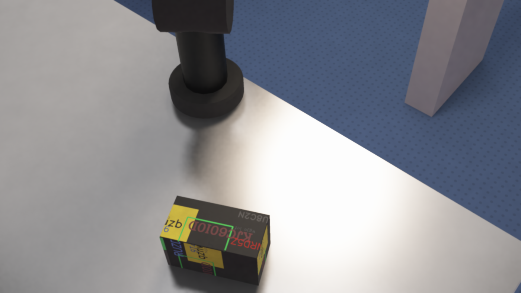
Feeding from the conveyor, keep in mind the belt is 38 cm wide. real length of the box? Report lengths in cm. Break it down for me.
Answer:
Distance from the camera ≈ 76.7 cm
Endpoints: (164, 227), (268, 251)
Span in the image = √((268 − 164)² + (251 − 227)²) = 107 px
Focal length ≈ 580 px
Real span = distance from the camera × span in the image / focal length = 76.7 × 107 / 580 = 14.1 cm
